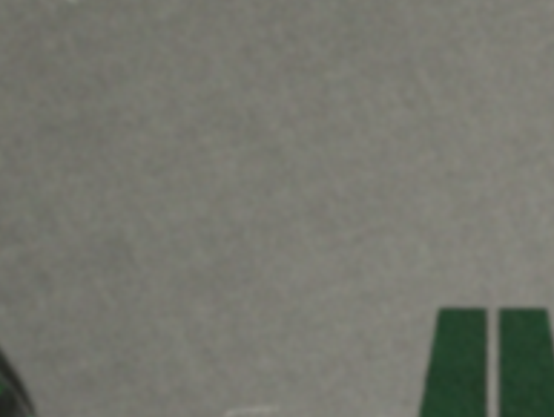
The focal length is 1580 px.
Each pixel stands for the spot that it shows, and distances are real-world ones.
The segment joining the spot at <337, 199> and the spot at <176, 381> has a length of 5.2 centimeters.
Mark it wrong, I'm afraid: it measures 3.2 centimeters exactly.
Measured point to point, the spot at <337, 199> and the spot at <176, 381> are 3.2 centimeters apart.
